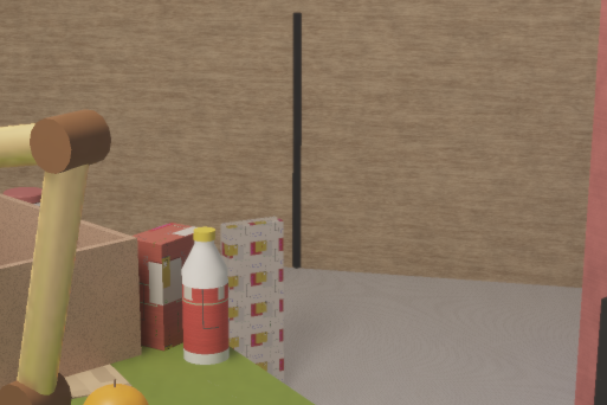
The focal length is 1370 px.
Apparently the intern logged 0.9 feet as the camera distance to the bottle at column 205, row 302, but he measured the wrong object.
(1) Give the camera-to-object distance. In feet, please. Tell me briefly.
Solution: The bottle at column 205, row 302 sits 6.1 feet from the camera.
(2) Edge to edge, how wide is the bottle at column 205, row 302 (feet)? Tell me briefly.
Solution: In reality, the bottle at column 205, row 302 is 0.2 feet wide.
